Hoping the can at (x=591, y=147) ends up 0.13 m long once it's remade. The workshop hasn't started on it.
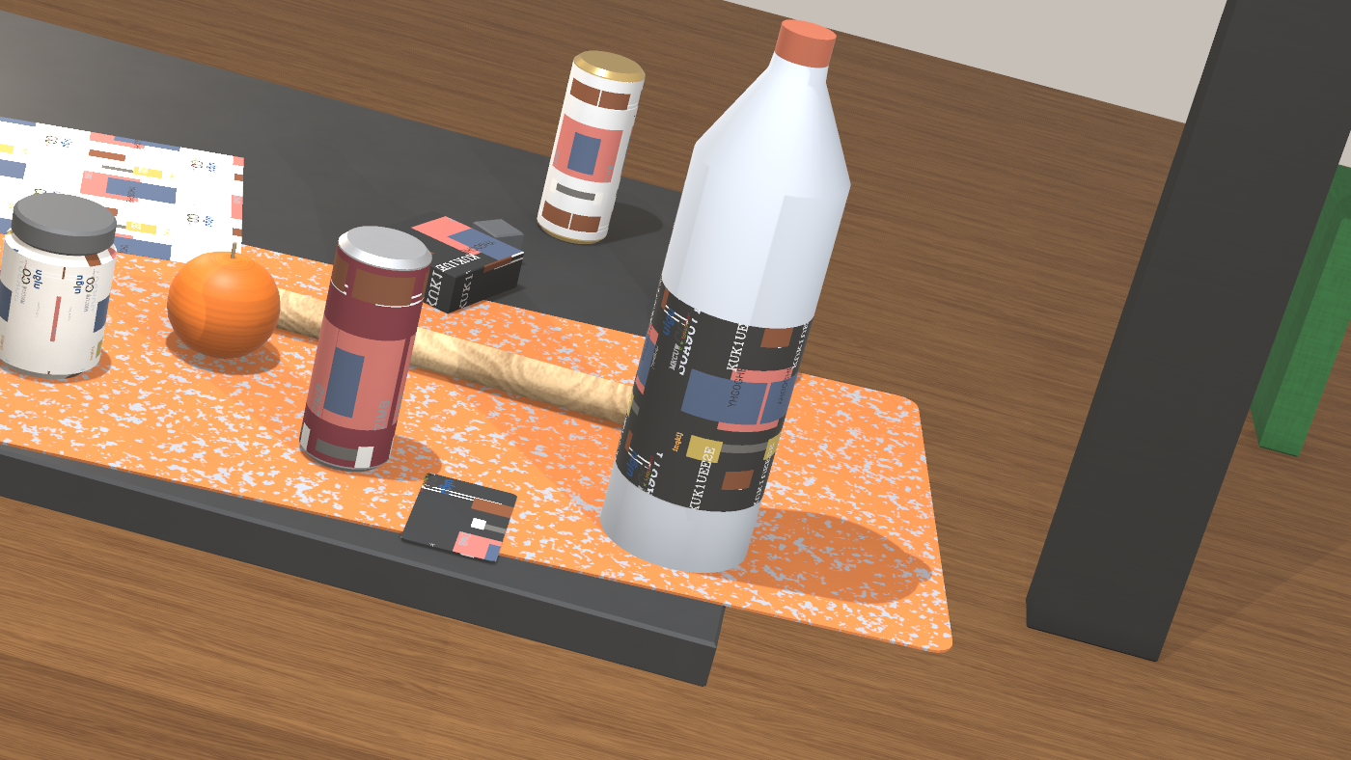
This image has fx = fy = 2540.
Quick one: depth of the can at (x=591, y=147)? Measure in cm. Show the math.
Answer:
Physical size ≈ 14.0 cm
Edges: (569, 241), (612, 53)
Apparent size = √((612 - 569)² + (241 - 53)²) = 193 px
Distance from the camera = focal length × physical size / apparent size = 2540 × 14.0 / 193 = 184.2 cm
